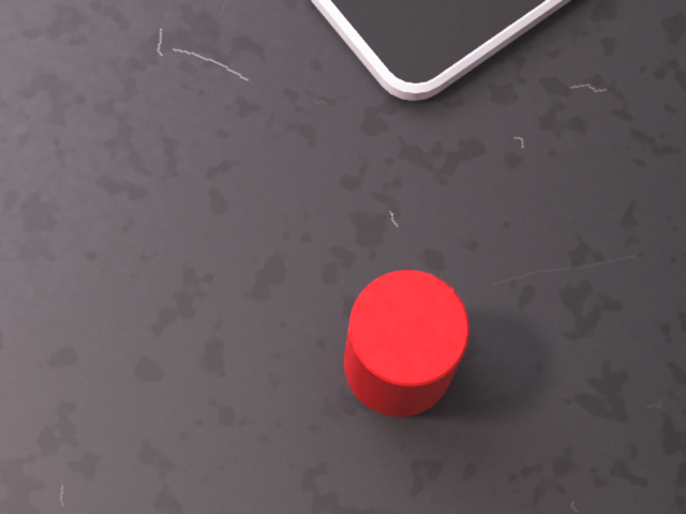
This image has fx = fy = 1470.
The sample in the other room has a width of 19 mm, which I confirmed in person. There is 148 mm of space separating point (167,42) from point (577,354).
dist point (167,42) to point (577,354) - 148 mm
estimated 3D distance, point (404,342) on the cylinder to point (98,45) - 135 mm
